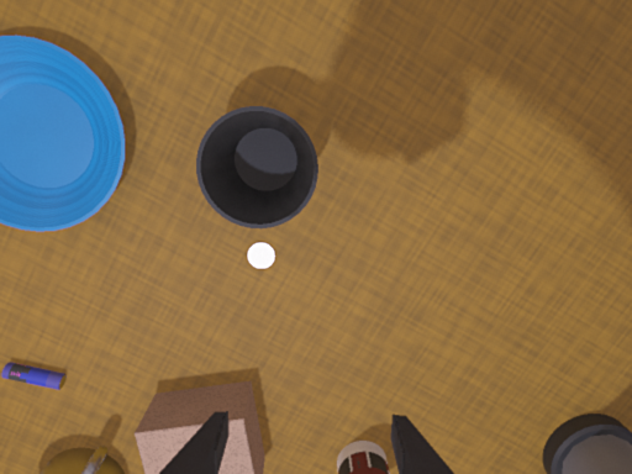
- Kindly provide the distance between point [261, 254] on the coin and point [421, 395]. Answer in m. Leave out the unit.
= 0.206
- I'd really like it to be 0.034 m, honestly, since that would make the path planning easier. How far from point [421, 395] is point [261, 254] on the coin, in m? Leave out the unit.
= 0.206
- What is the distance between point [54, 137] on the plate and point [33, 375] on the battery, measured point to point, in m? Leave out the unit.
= 0.212
